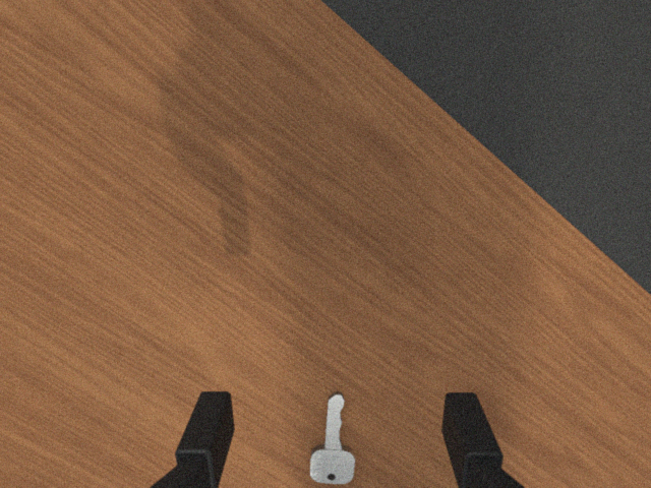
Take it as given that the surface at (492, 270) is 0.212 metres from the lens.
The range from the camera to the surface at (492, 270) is 0.212 metres.
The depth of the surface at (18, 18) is 0.18 metres.
